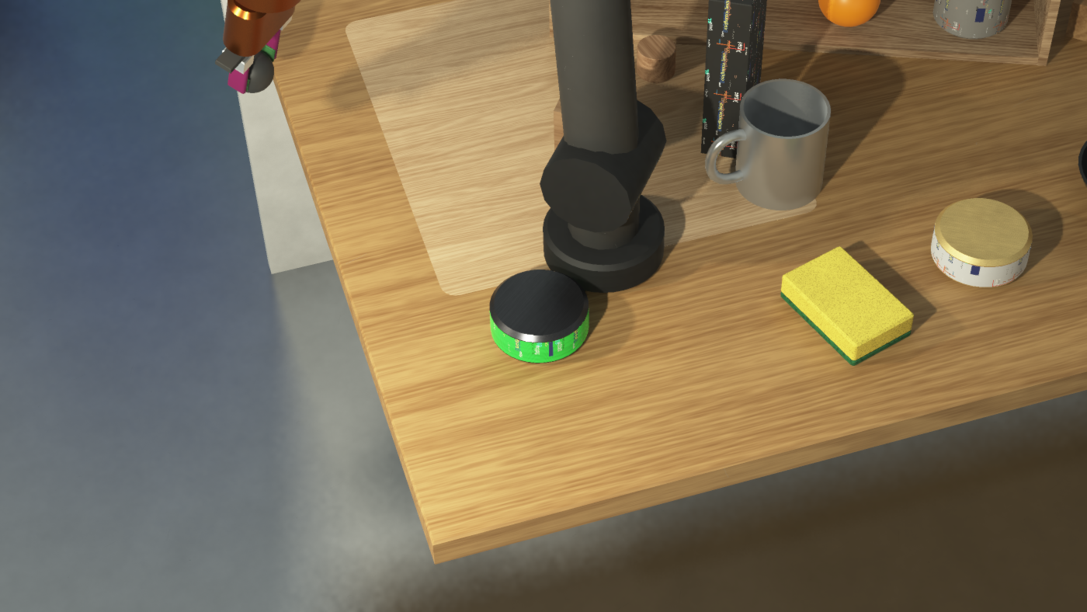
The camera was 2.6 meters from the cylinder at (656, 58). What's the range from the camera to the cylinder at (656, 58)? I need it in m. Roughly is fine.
2.6
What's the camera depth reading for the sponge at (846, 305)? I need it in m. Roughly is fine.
2.3
